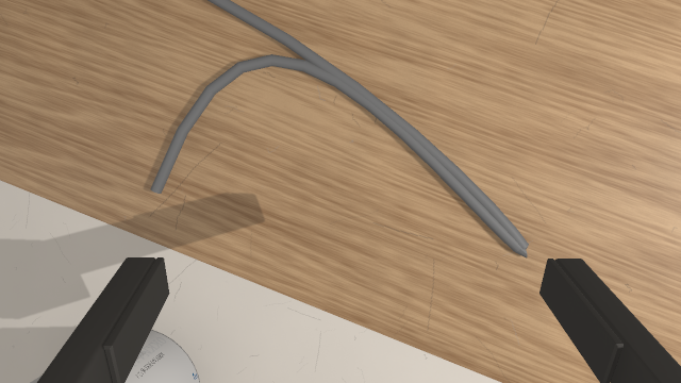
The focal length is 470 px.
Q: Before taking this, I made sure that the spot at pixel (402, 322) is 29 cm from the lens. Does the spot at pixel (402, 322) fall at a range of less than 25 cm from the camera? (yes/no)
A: No
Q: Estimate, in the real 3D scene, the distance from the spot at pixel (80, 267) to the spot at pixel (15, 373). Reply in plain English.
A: It comes to 9.3 cm.
